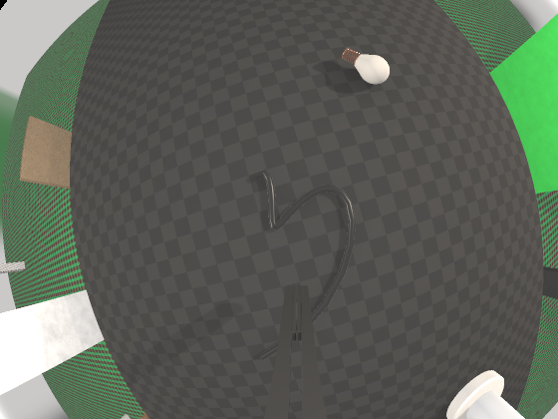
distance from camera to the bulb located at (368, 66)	6 inches.
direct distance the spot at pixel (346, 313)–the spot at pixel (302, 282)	1.8 inches.
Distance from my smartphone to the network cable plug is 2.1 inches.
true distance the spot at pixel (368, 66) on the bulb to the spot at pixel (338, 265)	6.7 inches.
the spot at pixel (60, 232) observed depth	50.6 inches.
